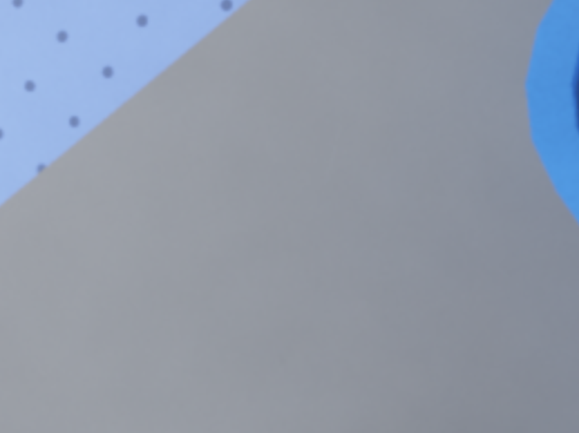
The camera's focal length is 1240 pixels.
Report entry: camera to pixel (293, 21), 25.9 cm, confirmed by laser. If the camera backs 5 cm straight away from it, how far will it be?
30.9 cm.
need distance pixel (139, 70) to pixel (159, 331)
5.7 cm.
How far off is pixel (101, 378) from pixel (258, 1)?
9 cm.
